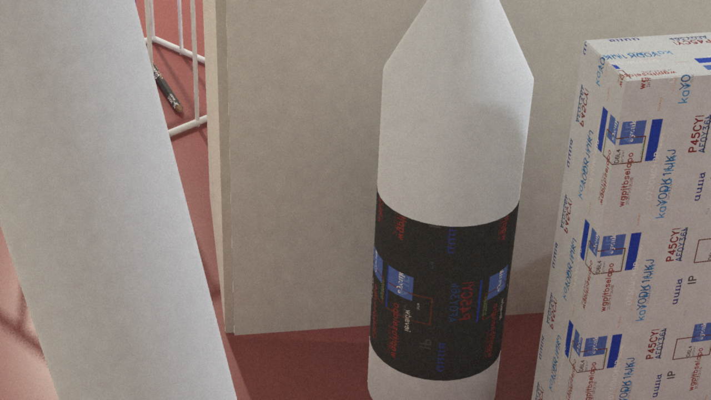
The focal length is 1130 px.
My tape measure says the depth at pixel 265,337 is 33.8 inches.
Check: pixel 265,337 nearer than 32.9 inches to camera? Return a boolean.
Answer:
false
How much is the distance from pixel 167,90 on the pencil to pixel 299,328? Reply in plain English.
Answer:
Straight line: 17.2 inches.
